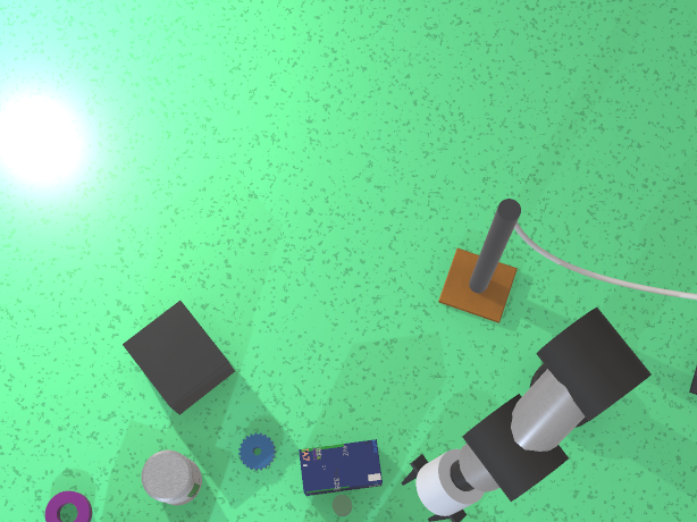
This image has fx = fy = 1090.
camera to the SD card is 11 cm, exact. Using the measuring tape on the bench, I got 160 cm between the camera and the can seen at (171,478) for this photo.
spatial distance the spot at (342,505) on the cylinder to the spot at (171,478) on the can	26 cm
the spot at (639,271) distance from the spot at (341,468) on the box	59 cm
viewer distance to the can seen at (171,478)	160 cm
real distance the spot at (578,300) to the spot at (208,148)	67 cm
